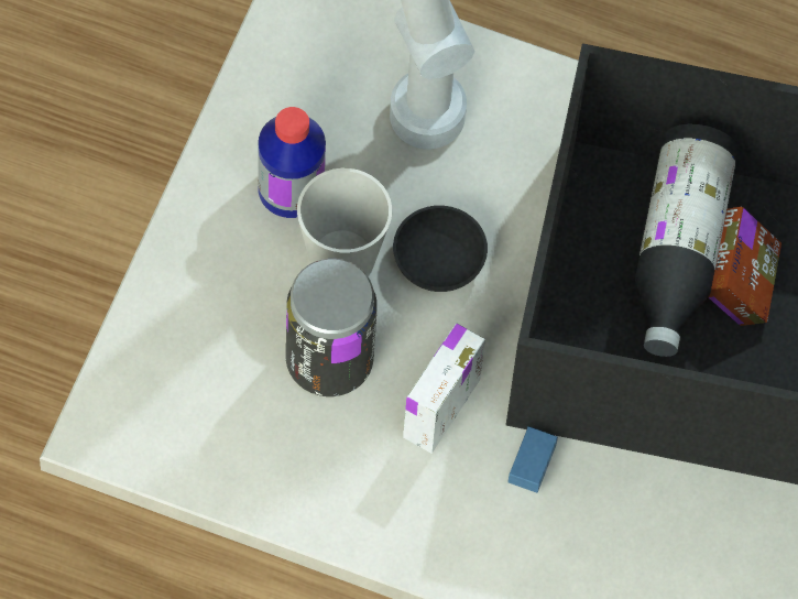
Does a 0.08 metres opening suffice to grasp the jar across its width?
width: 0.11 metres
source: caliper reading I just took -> nope
